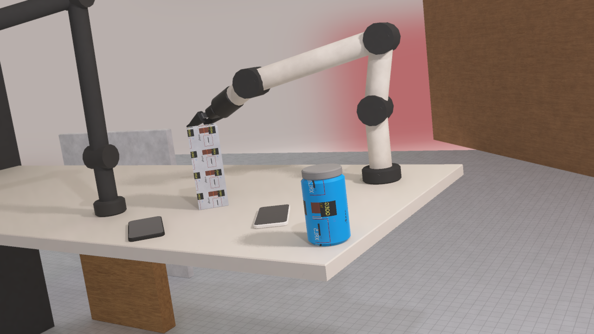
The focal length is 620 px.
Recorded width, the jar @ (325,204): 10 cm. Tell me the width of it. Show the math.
Physical span = 10.0 cm (your figure)
No estimate is needed, so the answer is 10.0 cm.
